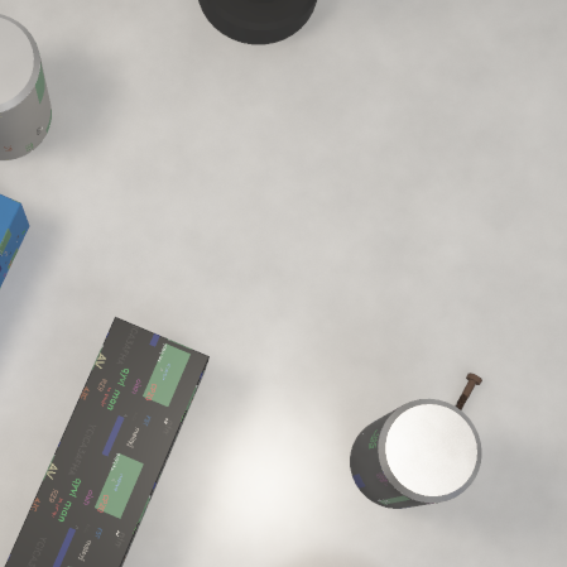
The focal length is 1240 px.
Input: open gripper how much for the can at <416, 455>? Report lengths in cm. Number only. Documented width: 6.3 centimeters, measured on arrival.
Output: 6.3
